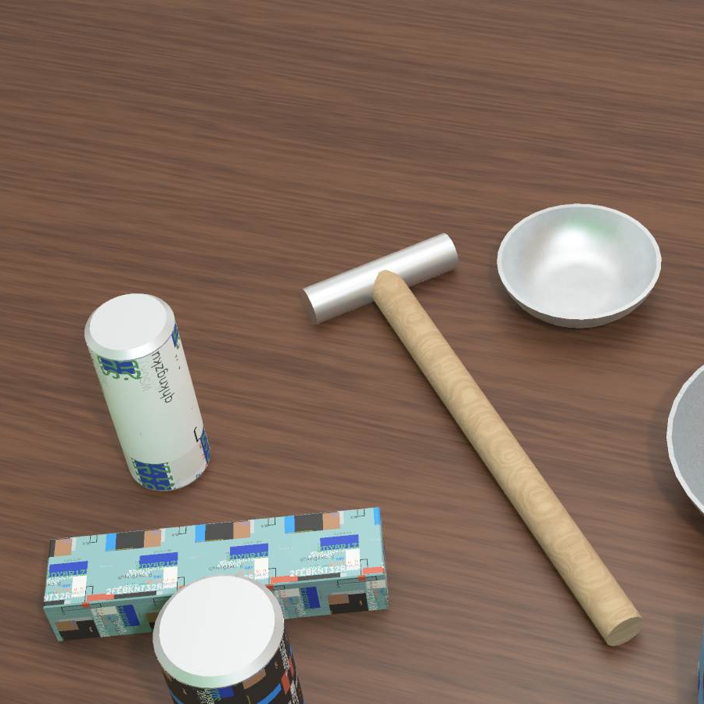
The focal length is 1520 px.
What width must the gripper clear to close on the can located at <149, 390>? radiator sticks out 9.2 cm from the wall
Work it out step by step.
Distance: about 91.5 cm
Opposite edges: (107, 404), (191, 380)
Apparent size = sqrt((191 - 107)^2 + (404 - 380)^2) = 87 px
Real size = distance * apparent size / focal length = 91.5 * 87 / 1520 = 5.2 cm
